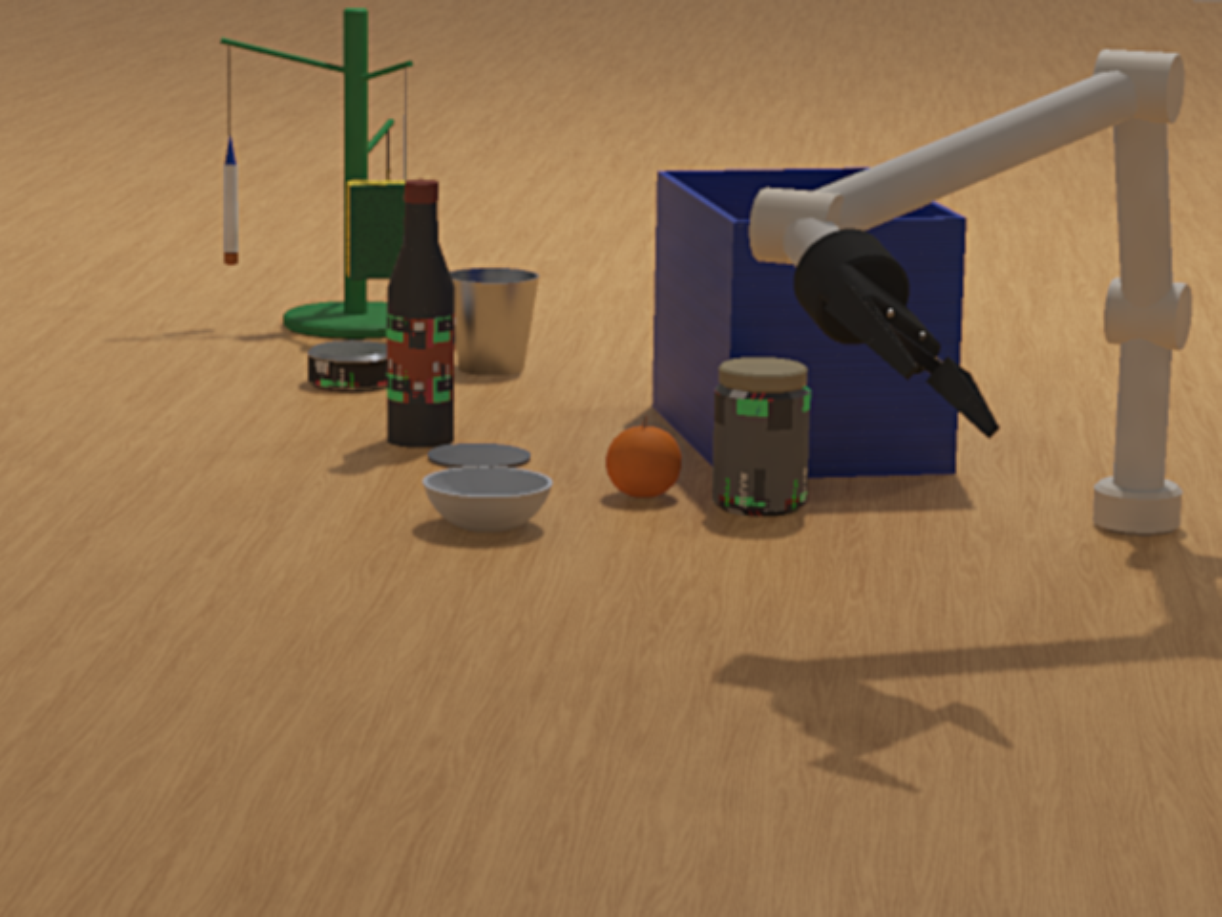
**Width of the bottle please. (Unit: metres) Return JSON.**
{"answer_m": 0.06}

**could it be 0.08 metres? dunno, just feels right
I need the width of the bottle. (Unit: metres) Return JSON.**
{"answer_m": 0.06}

